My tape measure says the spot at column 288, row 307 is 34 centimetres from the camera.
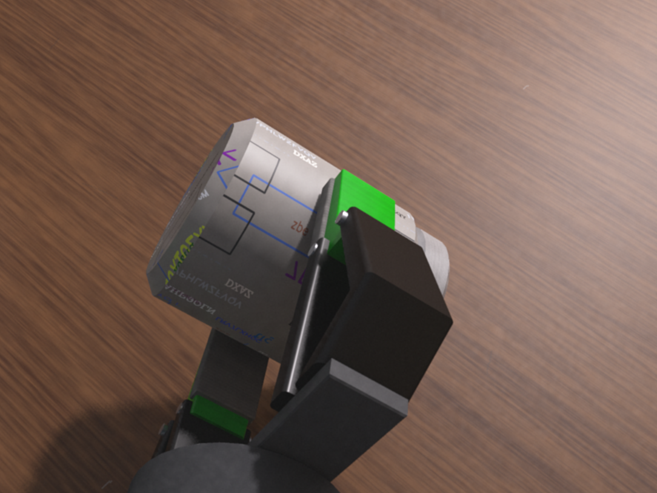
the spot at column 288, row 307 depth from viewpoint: 34 centimetres
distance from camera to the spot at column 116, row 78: 59 centimetres
